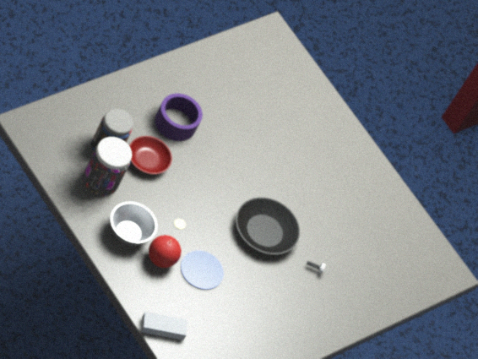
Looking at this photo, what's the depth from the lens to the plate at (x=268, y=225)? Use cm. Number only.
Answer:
503
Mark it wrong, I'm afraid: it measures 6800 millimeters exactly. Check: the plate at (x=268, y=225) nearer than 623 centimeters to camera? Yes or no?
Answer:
no
